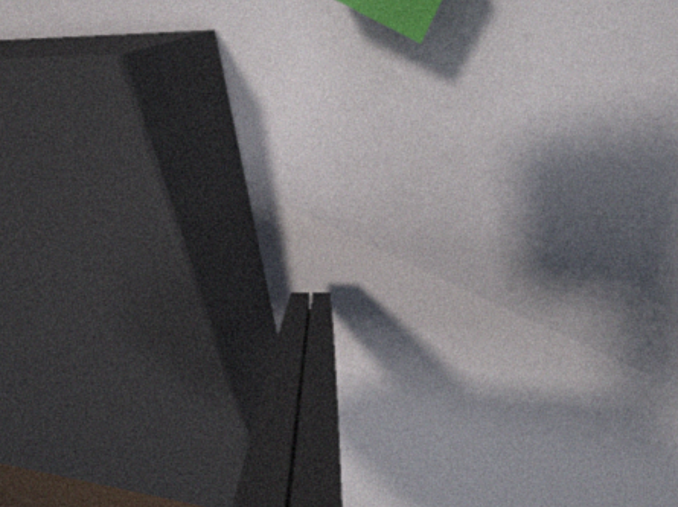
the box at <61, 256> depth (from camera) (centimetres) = 11
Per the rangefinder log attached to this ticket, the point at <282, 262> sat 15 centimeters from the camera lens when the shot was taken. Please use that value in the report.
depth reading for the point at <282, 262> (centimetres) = 15
